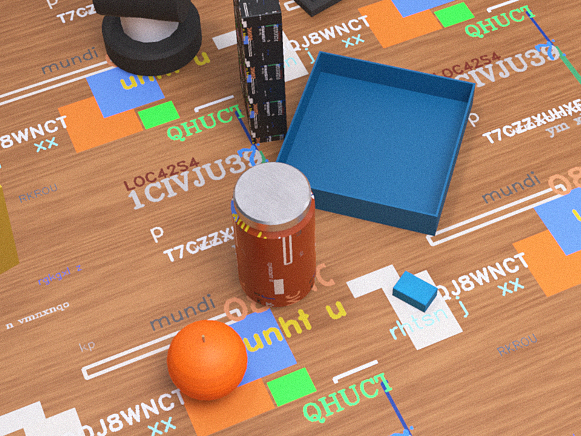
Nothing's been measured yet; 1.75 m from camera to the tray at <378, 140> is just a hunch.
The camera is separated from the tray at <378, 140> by 1.34 m.
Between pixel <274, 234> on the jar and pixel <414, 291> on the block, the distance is 0.18 m.
